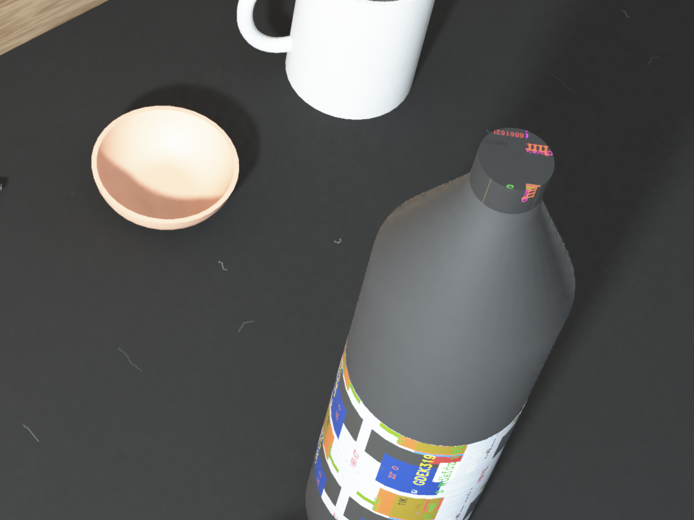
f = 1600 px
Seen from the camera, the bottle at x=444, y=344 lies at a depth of 653 millimetres.
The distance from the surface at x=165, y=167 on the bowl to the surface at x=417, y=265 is 354 millimetres.
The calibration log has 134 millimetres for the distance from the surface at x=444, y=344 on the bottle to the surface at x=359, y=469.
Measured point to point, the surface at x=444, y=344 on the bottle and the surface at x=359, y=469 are 134 millimetres apart.
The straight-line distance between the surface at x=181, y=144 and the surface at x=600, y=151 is 270 millimetres.
